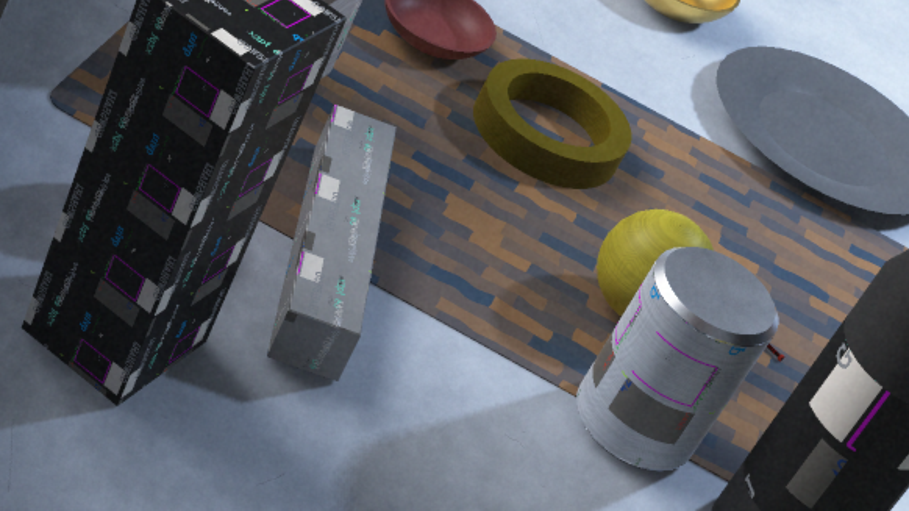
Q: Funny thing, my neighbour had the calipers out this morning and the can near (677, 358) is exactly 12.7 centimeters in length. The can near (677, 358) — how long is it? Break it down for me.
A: True span ≈ 12.7 cm (given)
There's nothing to calculate: the length is 12.7 cm.
